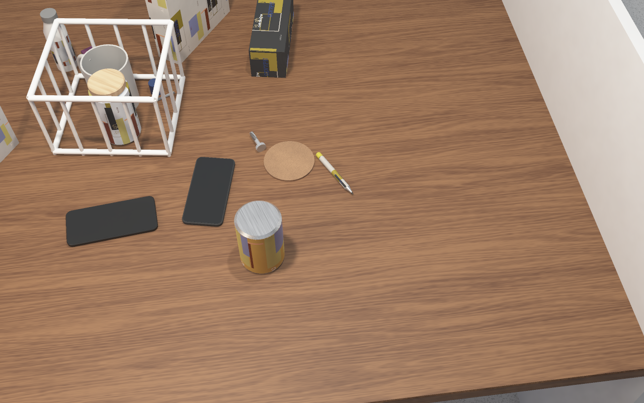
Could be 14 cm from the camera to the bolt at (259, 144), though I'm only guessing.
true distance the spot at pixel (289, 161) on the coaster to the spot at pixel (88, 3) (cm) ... 64.4
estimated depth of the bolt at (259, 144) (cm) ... 132.9
